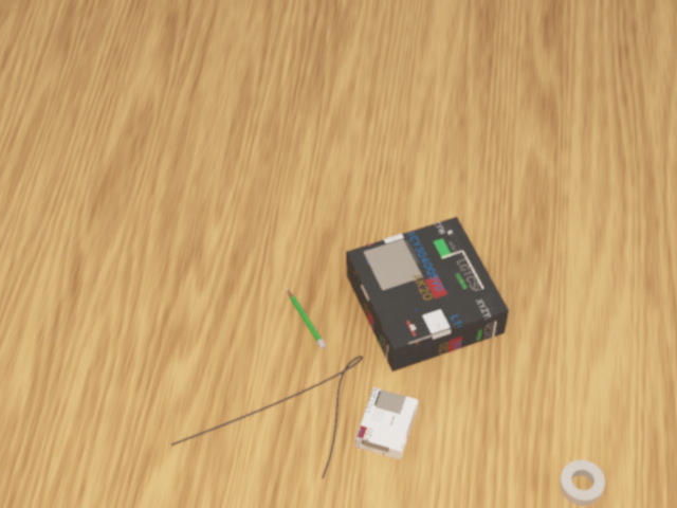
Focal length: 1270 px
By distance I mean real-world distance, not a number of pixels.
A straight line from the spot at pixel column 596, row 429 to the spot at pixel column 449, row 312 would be 1 foot long.
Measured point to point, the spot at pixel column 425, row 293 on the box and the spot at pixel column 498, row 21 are 2 feet apart.
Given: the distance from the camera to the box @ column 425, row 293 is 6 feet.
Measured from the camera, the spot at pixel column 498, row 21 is 7 feet away.
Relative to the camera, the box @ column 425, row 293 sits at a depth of 6 feet.
